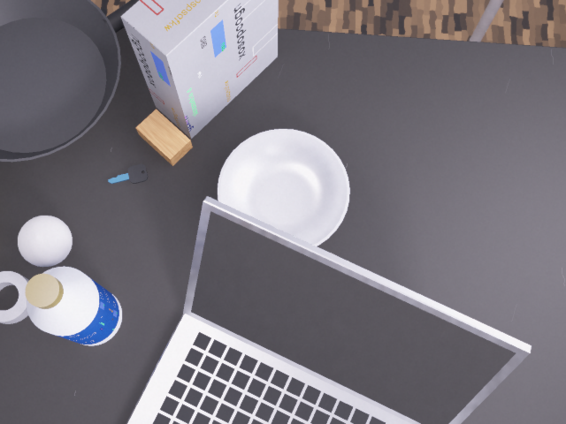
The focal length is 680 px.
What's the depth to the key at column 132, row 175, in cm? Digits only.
81
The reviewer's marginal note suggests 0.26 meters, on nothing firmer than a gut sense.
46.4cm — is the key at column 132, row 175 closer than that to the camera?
No
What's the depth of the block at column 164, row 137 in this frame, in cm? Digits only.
80.4
